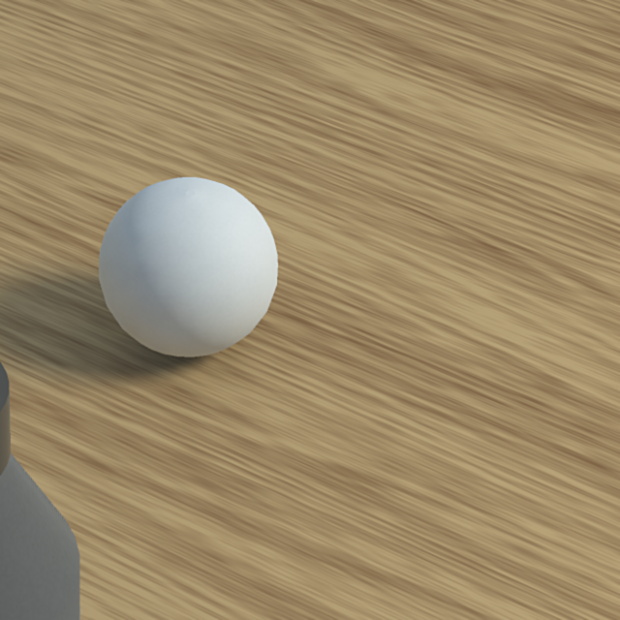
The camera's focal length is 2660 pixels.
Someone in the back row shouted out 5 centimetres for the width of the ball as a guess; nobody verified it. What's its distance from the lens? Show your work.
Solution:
Physical span ≈ 4.2 cm
Endpoints: (99, 267), (277, 267)
Span in the image = 277 - 99 = 178 px
Depth = focal length · physical span / span in the image = 2660 · 4.2 / 178 = 62.8 cm
